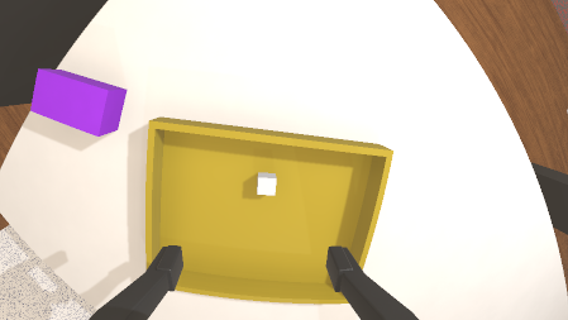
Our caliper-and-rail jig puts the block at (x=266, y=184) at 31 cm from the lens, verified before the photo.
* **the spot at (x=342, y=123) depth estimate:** 32.6 cm
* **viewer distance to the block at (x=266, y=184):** 31 cm
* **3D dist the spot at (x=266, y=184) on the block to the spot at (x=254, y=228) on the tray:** 6.5 cm
